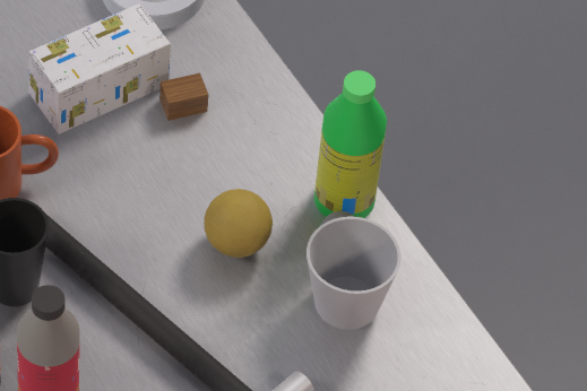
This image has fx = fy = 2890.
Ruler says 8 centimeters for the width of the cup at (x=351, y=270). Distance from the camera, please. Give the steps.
Actual size = 8.0 cm (given)
Edge pixels: (310, 273), (396, 273)
Size in pixels = 396 - 310 = 86 px
Depth = focal length * actual size / size in pixels = 2890 * 8.0 / 86 = 268.8 cm
